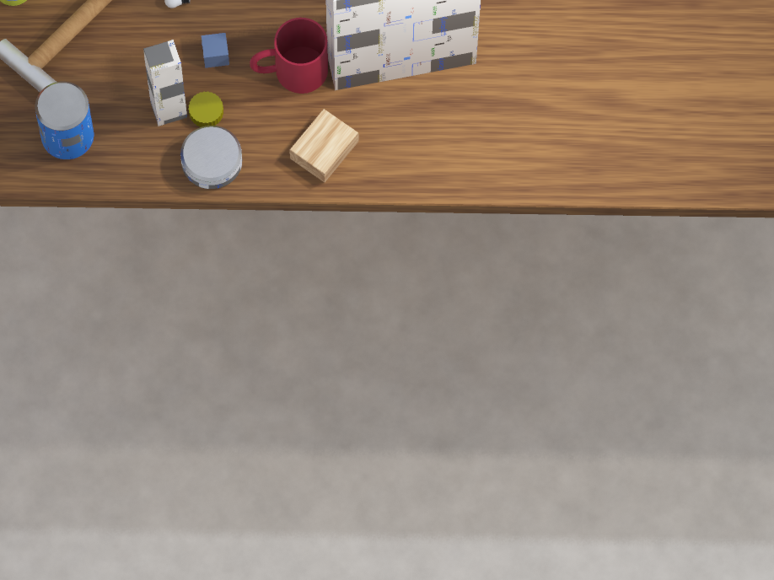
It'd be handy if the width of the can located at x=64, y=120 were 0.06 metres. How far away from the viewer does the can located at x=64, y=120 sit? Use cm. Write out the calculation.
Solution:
Actual size ≈ 7.2 cm
Edges: (38, 125), (90, 116)
Apparent size = √((90 − 38)² + (125 − 116)²) = 53 px
Focal length ≈ 3530 px
Distance from the camera = focal length × actual size / apparent size = 3530 × 7.2 / 53 = 479.5 cm
